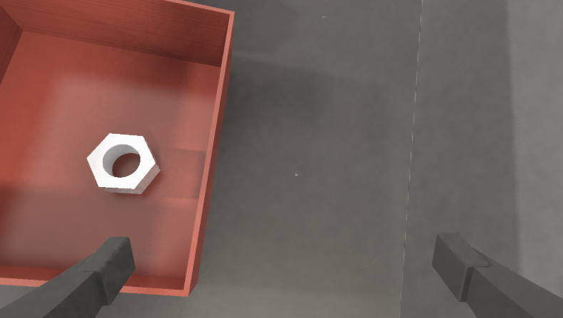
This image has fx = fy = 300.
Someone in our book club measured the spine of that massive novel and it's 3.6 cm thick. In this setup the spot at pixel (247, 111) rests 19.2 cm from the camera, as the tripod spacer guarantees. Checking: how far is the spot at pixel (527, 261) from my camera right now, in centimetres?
About 27.7 cm
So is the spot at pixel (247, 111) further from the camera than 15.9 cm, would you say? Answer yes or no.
Yes
